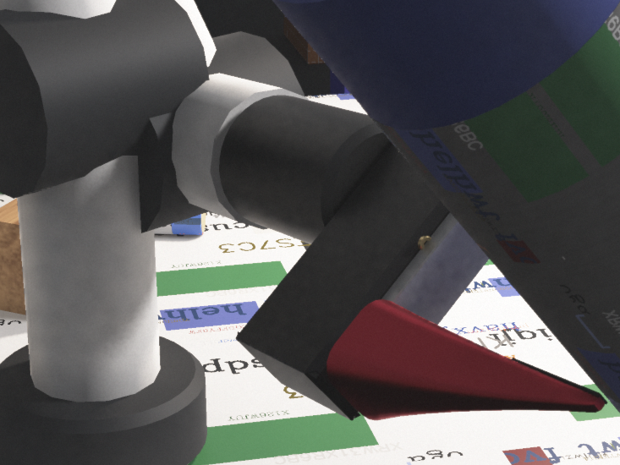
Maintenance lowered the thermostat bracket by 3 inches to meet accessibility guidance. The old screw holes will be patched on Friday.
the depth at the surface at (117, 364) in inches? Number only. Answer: 25.6
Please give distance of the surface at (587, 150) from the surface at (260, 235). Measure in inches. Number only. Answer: 22.4
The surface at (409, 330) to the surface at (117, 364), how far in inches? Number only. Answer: 8.2
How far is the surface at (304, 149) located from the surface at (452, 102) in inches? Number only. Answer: 8.3
